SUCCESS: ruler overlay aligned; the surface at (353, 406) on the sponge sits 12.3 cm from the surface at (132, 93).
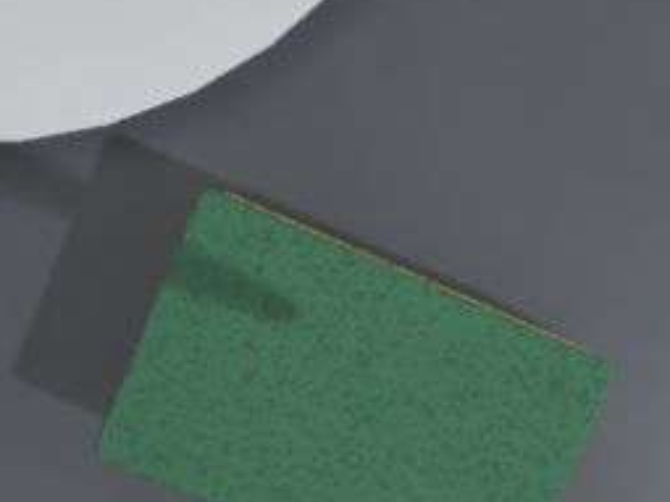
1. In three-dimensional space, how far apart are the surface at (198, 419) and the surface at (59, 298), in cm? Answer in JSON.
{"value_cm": 7.8}
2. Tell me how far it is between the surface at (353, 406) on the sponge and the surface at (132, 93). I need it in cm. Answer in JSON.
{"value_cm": 12.3}
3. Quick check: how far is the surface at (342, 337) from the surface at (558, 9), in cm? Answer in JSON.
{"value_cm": 13.9}
